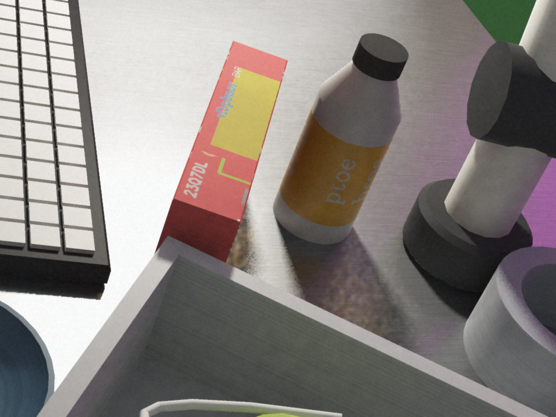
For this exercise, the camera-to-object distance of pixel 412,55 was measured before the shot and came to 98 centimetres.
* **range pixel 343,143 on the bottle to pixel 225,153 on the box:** 10.1 centimetres.
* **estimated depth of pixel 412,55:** 98 centimetres.
